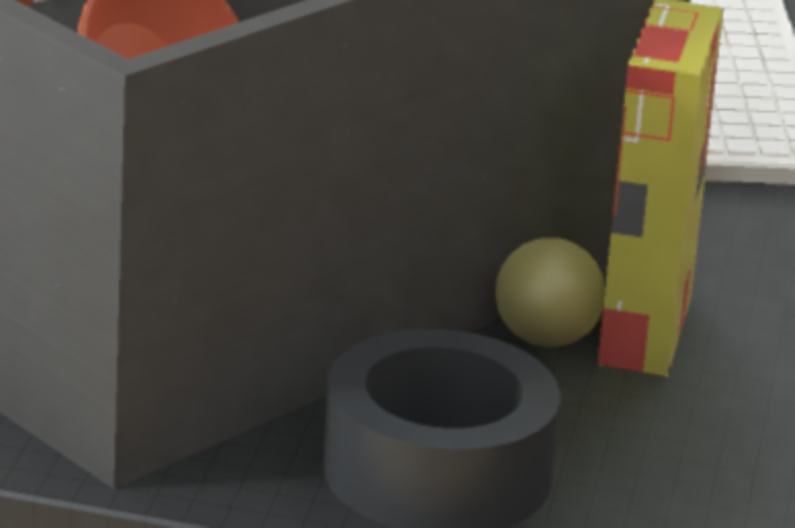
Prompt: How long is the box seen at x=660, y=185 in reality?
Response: 0.19 metres

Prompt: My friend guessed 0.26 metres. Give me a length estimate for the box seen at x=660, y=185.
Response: 0.19 metres

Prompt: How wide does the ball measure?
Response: 0.05 metres

